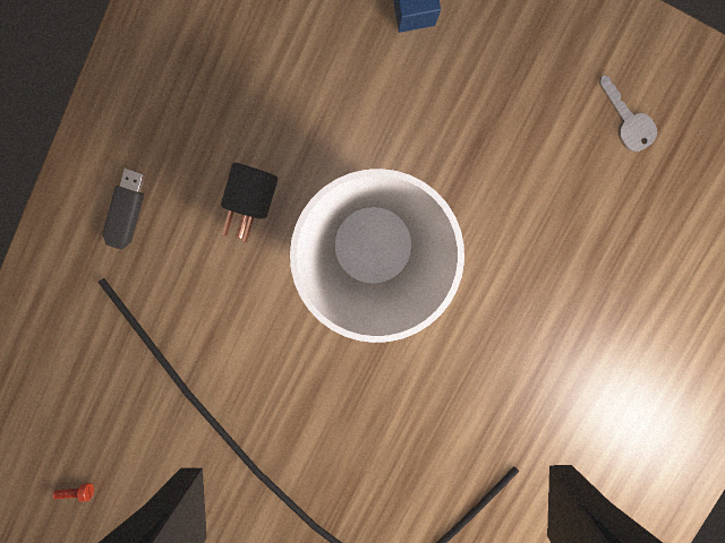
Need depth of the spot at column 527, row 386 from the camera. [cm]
roughly 31.6 cm
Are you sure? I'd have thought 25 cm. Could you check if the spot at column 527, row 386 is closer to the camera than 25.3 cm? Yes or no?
no
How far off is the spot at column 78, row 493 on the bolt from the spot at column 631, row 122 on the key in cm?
roughly 43.7 cm
